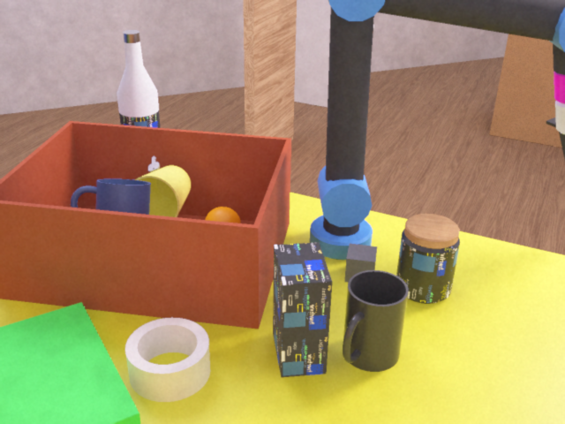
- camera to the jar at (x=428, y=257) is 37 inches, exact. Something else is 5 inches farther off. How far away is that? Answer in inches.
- 42 inches
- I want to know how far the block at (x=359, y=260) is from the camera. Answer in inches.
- 39.7 inches
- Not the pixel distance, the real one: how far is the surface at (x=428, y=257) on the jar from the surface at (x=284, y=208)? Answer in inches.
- 10.7 inches
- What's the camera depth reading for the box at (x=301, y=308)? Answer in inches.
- 31.2 inches
